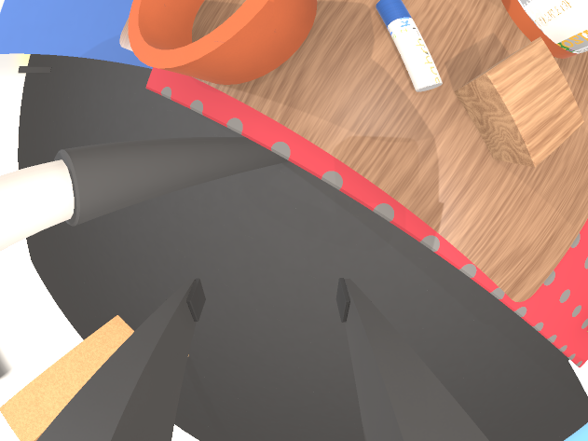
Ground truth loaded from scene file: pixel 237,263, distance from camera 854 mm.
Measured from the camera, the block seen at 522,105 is 43 mm away.
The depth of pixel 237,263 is 854 mm.
